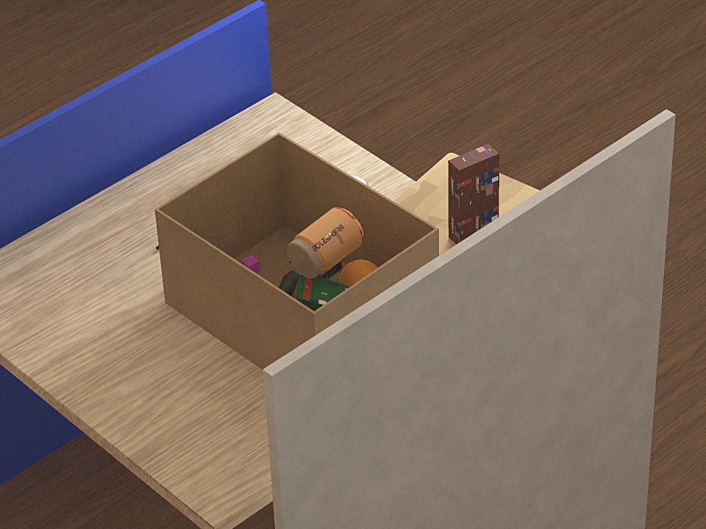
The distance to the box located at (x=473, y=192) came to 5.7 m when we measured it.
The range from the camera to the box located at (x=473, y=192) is 5.7 m.
